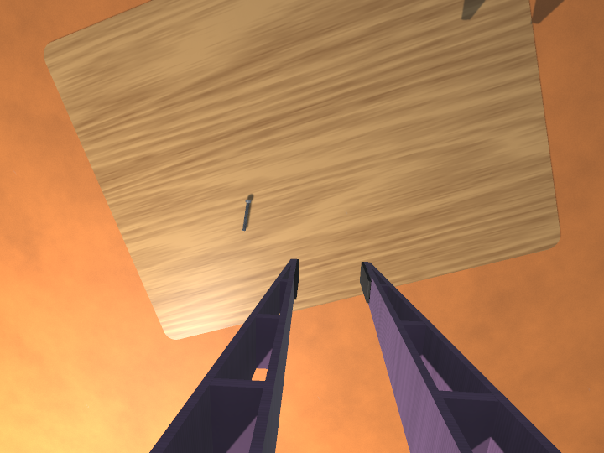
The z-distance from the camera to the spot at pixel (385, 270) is 0.27 meters.
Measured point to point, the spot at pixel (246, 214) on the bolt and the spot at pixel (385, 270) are 0.13 meters apart.
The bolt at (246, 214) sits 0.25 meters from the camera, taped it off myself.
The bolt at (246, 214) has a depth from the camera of 0.25 meters.
